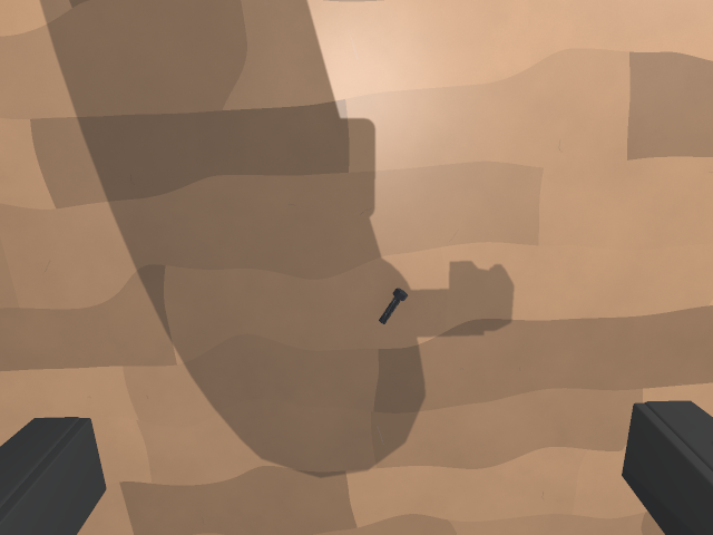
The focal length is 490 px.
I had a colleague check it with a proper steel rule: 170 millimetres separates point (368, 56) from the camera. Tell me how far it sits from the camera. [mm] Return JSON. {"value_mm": 170}
